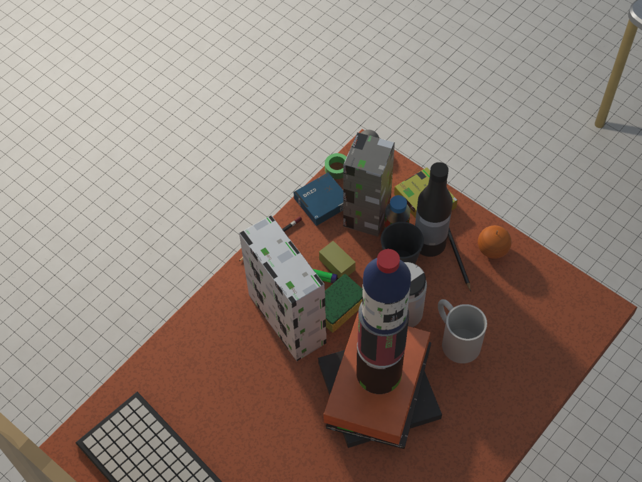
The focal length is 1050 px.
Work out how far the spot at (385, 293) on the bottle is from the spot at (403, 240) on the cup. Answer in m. 0.5 m.
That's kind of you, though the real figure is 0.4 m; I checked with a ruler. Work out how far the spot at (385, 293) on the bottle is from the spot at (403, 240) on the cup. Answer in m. 0.4 m.
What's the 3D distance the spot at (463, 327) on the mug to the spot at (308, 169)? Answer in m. 1 m.
